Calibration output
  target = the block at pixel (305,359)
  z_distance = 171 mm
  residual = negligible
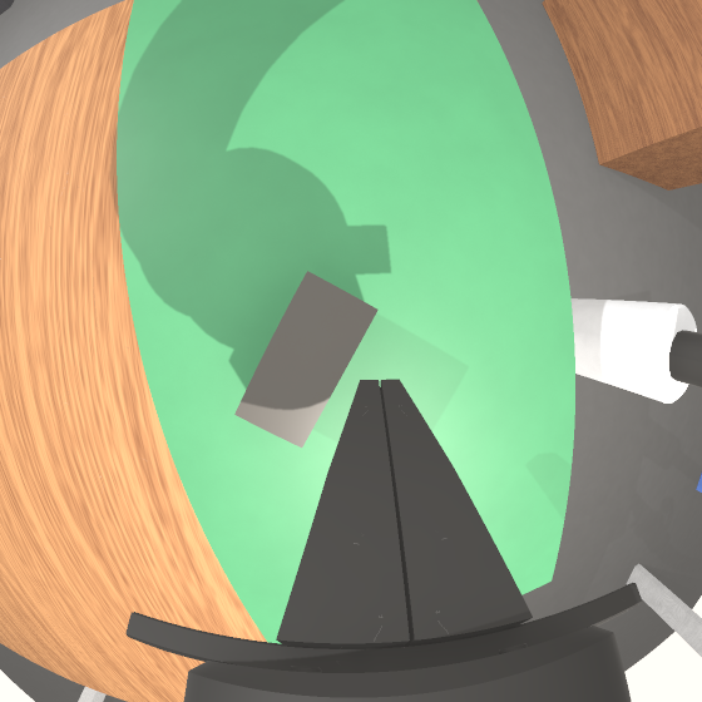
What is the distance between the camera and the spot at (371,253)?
207 mm
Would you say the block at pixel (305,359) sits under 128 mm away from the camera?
nope
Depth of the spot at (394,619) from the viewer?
50 mm
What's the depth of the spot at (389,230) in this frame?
206 mm
